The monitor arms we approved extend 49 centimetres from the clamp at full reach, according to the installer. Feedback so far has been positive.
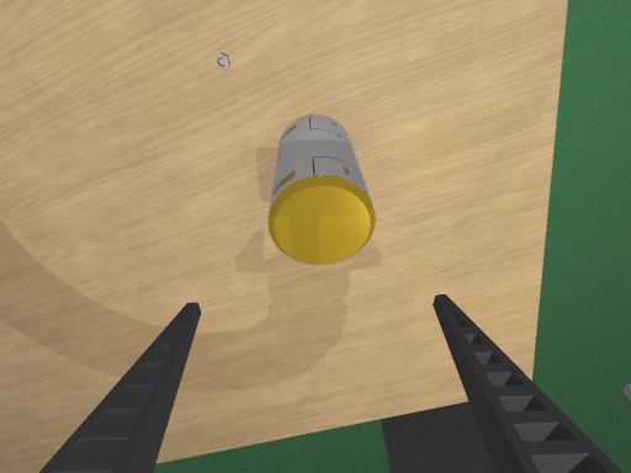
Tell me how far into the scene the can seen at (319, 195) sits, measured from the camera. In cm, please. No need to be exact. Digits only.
18

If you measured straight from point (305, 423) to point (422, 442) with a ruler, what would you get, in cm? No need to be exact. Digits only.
130

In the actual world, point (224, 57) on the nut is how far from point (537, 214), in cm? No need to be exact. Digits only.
34

